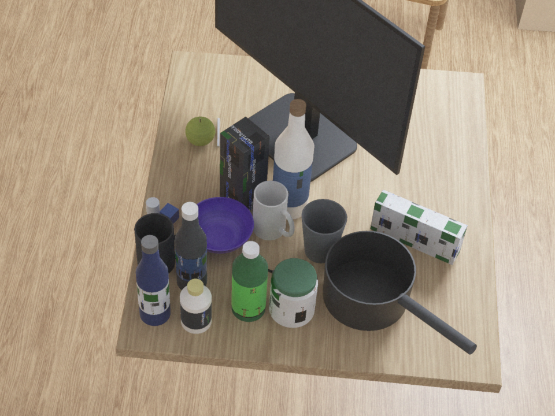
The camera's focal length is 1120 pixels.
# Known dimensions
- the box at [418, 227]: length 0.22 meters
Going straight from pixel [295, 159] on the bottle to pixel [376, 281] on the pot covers 0.35 meters.
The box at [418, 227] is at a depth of 2.6 meters.
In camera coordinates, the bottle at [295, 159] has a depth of 2.54 meters.
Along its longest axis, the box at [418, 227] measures 0.22 meters.
